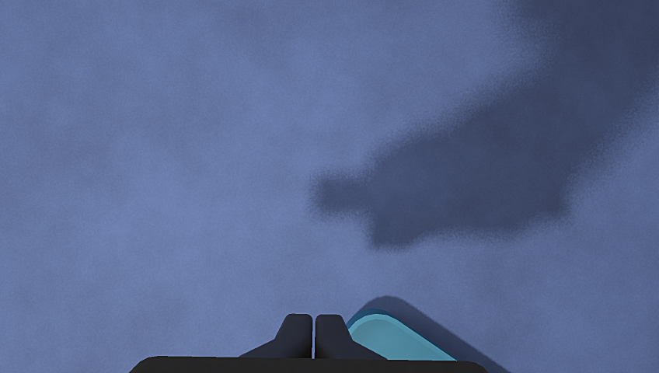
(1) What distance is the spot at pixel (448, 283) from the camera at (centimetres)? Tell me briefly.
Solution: Approximately 23.7 centimetres.
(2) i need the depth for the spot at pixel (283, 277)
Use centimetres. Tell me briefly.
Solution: Roughly 23.6 centimetres.
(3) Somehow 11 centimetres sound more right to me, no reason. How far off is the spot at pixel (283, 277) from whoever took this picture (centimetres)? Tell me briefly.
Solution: The camera is 23.6 centimetres from the spot at pixel (283, 277).
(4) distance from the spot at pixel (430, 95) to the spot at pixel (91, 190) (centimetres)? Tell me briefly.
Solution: 16.5 centimetres
